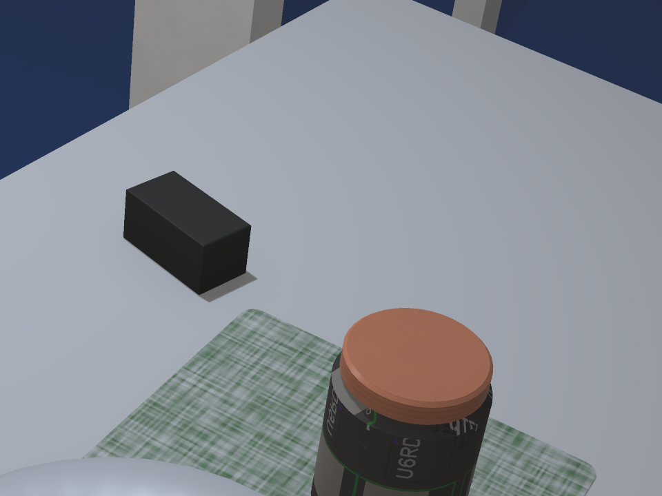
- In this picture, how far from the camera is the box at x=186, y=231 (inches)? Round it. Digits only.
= 36
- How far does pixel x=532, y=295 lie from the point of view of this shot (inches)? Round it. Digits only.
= 38
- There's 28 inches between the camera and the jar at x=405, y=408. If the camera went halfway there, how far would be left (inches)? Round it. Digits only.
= 14
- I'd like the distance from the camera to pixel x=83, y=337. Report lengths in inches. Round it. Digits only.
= 35
